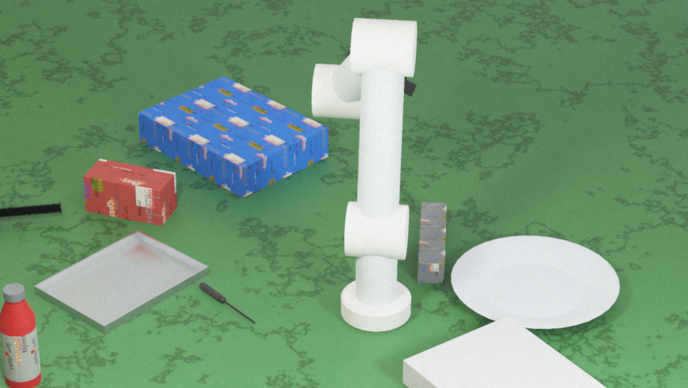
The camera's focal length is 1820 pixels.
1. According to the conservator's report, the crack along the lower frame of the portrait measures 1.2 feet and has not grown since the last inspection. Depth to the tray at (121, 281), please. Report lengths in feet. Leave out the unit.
9.4
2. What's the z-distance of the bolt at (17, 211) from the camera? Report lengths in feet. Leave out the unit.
9.8
